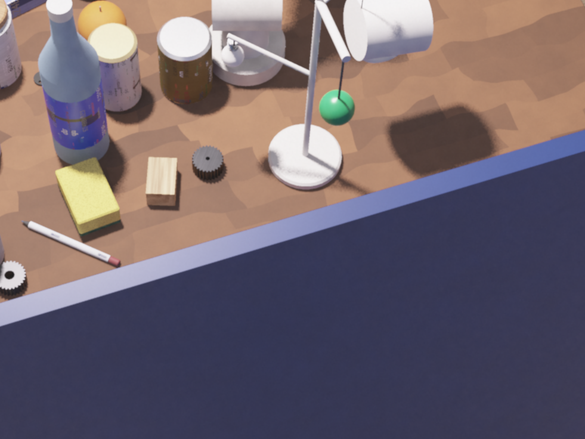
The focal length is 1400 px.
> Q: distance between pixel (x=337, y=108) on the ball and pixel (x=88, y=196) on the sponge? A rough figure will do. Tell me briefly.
Roughly 0.39 m.
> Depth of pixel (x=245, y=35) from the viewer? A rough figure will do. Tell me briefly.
The camera is 1.91 m from pixel (x=245, y=35).
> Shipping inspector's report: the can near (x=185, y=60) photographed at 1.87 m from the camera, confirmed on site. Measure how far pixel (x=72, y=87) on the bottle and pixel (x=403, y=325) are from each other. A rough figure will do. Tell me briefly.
It comes to 0.57 m.
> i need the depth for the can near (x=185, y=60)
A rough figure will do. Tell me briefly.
It's 1.87 m, as stated.
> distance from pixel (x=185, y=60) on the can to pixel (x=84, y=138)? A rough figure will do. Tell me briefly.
Straight line: 0.17 m.
